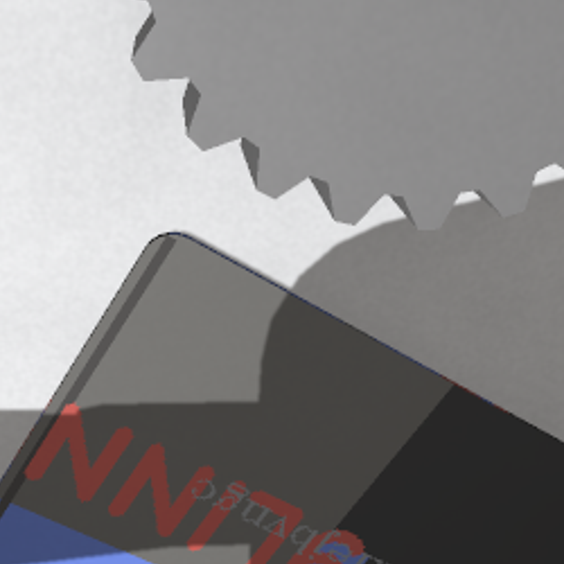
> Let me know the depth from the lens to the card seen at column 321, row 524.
100 mm
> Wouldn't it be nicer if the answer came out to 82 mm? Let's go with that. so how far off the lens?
100 mm
